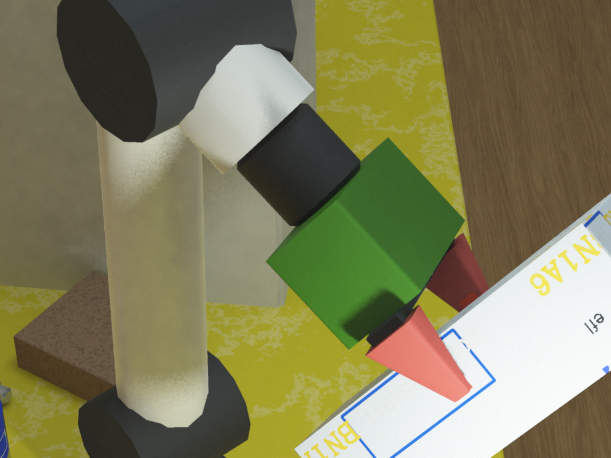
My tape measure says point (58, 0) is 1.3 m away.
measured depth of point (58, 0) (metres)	1.3
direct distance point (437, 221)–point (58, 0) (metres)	0.515
